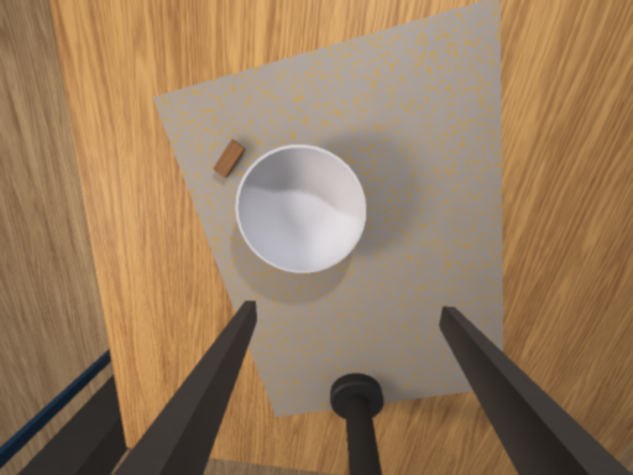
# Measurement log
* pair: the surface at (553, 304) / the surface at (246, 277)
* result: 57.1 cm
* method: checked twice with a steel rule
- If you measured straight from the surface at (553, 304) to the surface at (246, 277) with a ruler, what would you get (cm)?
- 57.1 cm.
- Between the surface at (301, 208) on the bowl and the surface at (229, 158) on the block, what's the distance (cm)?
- About 13.6 cm.
